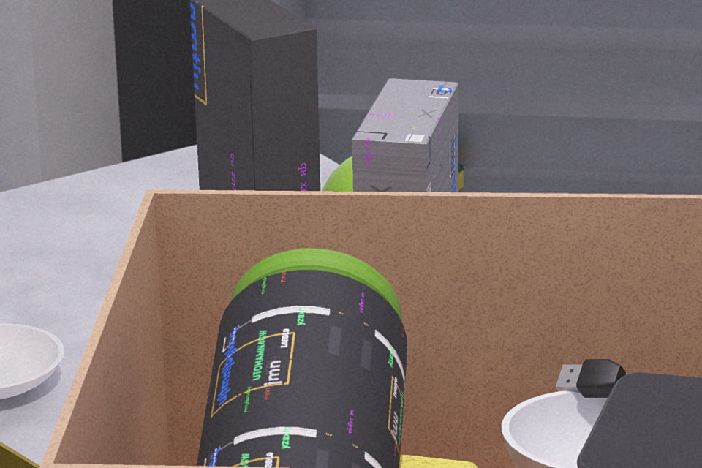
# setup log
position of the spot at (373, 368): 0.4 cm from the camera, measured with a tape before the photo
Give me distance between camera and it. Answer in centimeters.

That 0.4 cm doesn't fit this picture. I'd estimate 93.4 cm.

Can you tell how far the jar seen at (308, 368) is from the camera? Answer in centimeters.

The jar seen at (308, 368) sits about 91.7 cm away.

